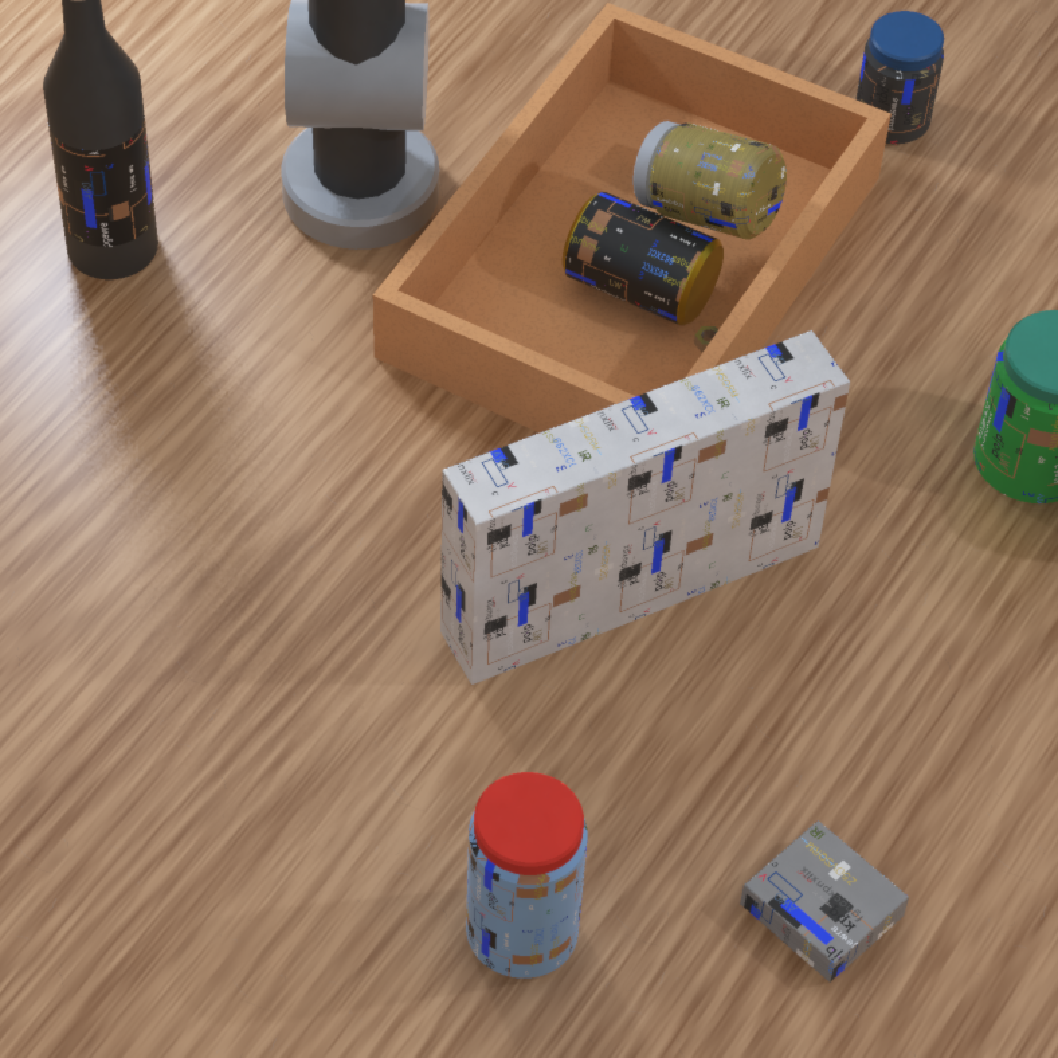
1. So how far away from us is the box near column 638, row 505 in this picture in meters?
1.96 m.
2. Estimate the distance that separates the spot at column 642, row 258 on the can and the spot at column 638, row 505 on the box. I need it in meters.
0.31 m or so.
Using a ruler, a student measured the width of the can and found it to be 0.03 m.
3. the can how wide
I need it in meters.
0.03 m, as you mentioned.
